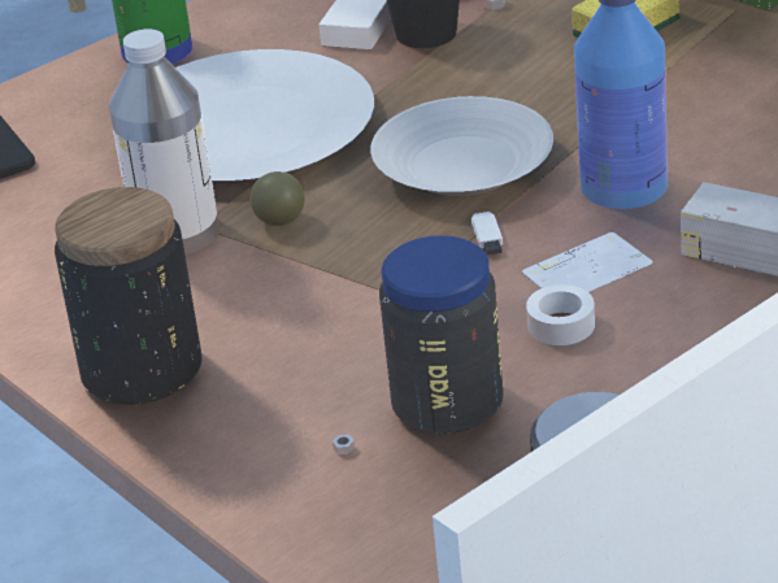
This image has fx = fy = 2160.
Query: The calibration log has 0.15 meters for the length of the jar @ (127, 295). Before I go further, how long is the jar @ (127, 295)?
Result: 0.15 meters
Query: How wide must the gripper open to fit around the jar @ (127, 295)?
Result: about 0.08 meters
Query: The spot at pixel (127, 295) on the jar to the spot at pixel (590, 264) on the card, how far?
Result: about 0.36 meters
